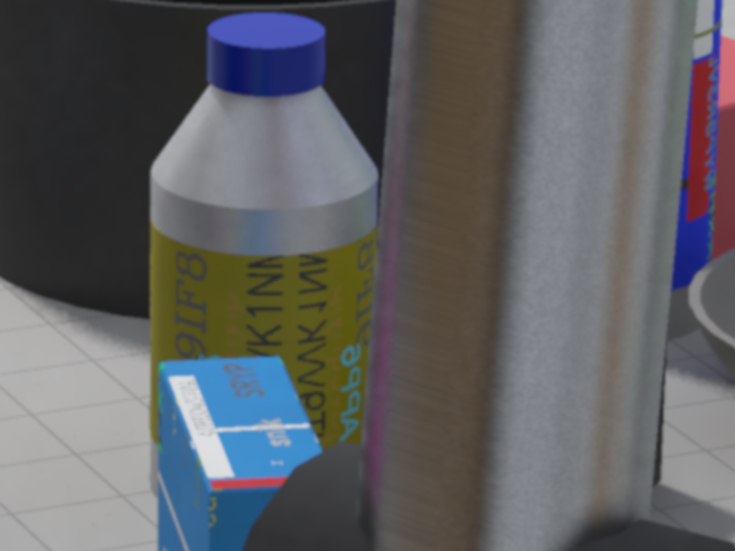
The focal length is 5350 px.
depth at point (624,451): 880 mm
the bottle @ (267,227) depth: 1355 mm
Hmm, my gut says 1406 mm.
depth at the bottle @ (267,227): 1355 mm
